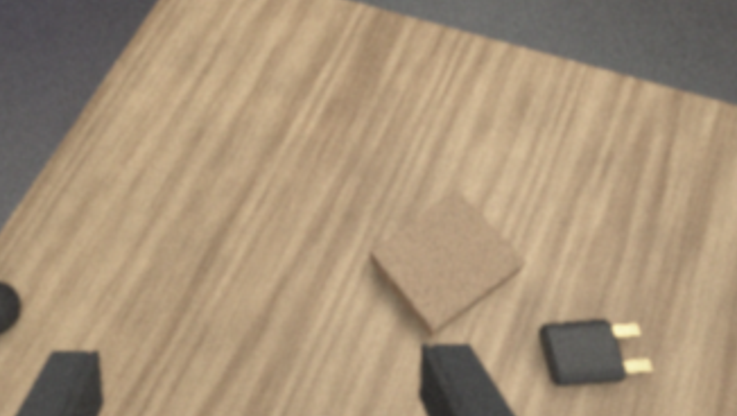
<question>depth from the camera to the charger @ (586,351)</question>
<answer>I'd say 0.444m.</answer>
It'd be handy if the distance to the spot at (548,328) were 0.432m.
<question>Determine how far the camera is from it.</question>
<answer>0.449m.</answer>
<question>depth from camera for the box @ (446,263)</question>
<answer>Roughly 0.454m from the viewpoint.</answer>
